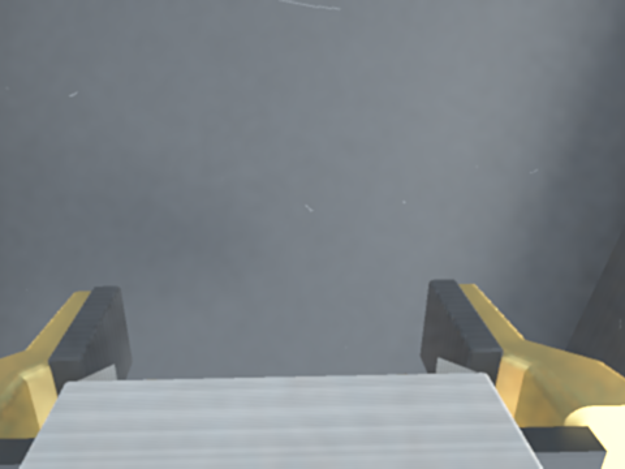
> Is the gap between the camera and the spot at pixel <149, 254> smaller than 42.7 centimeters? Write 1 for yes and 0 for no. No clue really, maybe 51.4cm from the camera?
1
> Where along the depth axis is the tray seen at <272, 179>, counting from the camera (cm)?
15.2 centimeters
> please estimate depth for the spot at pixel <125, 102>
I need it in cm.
13.9 centimeters
